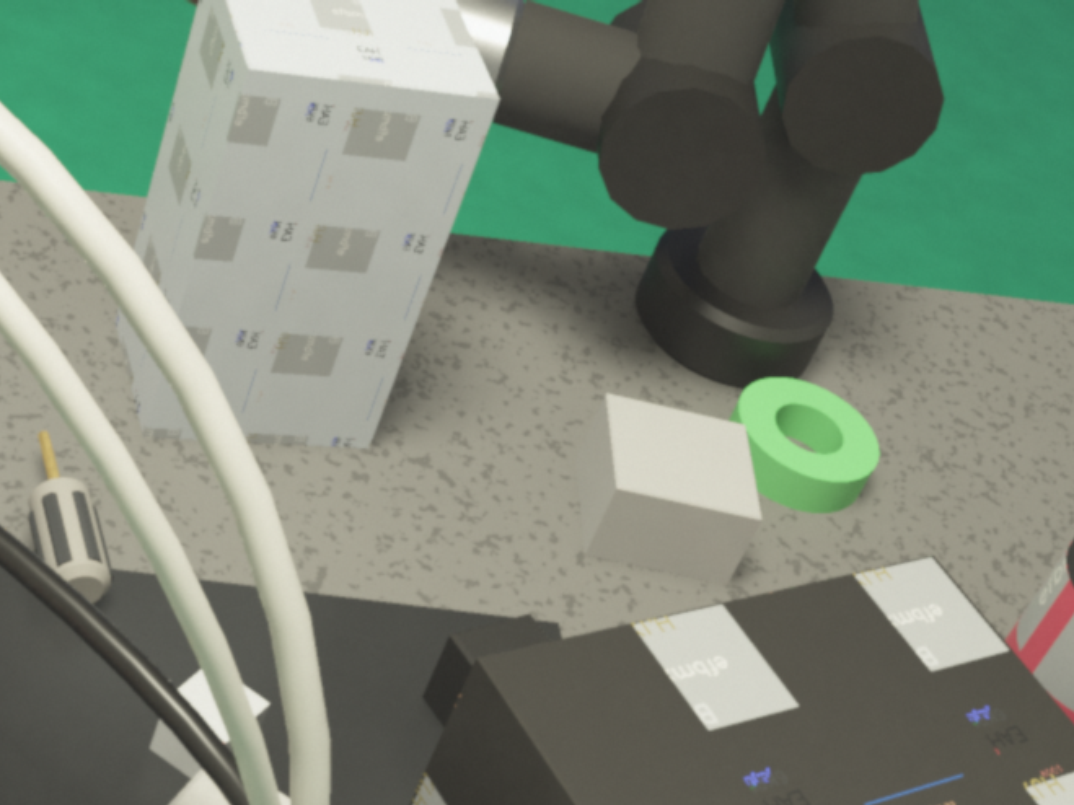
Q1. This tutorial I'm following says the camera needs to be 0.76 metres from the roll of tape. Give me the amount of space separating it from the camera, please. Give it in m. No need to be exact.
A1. 1 metre

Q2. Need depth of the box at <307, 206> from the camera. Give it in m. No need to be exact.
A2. 0.81 metres

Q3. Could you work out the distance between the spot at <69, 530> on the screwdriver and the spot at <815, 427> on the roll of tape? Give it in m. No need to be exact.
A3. 0.36 metres

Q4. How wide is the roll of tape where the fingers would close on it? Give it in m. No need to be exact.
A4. 0.06 metres

